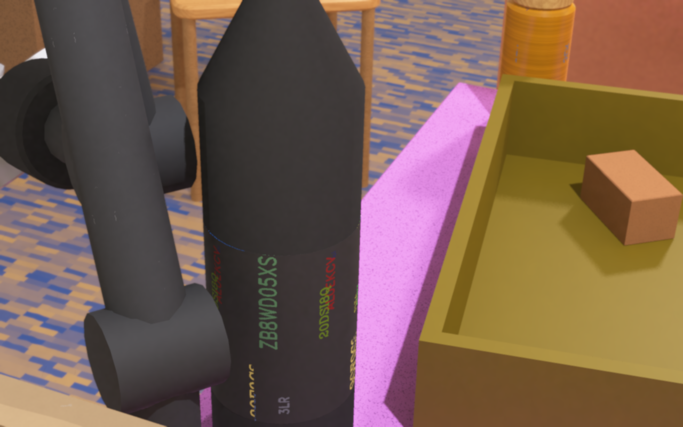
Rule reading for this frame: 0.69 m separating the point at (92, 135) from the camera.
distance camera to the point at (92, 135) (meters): 0.69
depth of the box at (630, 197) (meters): 1.112
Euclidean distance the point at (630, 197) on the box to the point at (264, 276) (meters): 0.481
